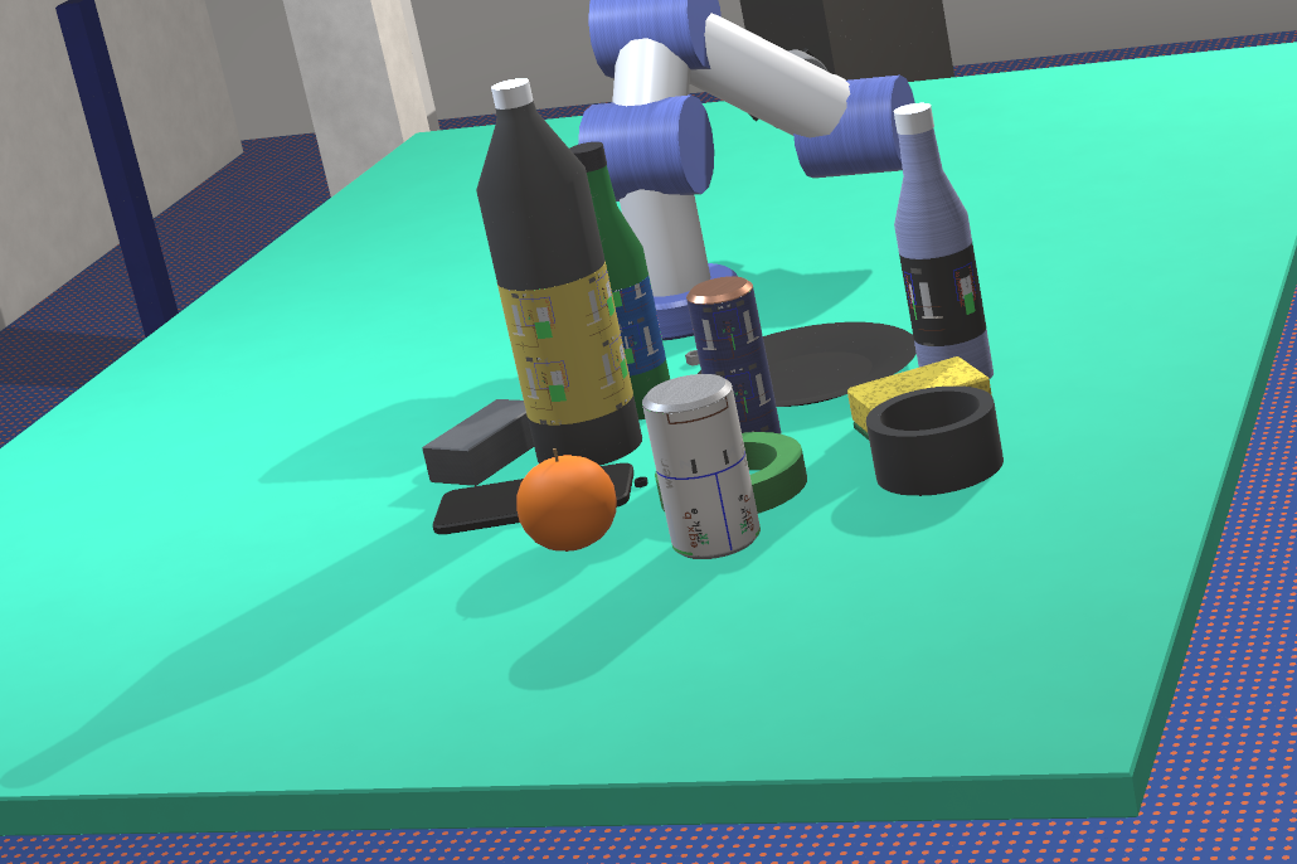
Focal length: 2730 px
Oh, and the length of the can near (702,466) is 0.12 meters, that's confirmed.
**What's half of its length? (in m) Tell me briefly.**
That comes to 0.06 meters.

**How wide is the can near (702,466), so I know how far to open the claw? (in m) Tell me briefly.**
0.06 meters

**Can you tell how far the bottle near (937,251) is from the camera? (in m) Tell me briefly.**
It's 1.96 meters away.

